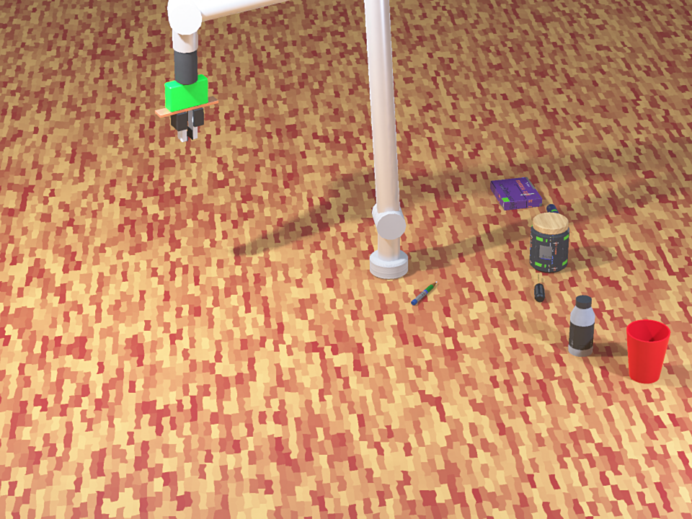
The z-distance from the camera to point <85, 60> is 14.6 ft.
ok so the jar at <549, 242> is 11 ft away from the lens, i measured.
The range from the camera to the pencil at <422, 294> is 10.8 ft.
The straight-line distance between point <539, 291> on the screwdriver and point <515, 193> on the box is 1.4 ft.
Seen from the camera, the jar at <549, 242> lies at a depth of 11 ft.
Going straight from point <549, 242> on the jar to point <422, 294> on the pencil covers 0.9 ft.
